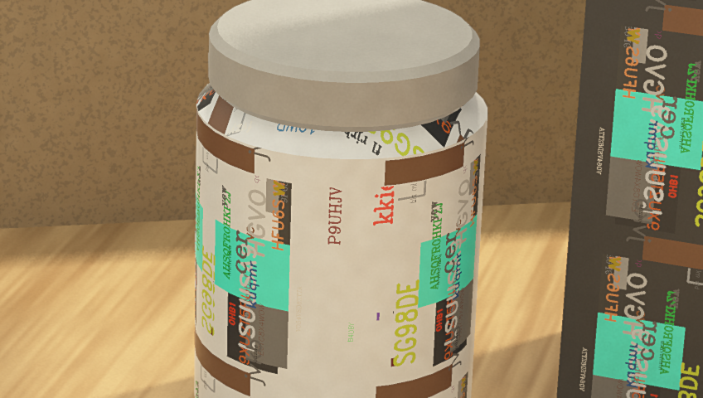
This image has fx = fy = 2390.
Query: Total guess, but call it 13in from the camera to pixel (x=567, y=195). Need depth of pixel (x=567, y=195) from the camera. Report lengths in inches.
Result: 30.1in
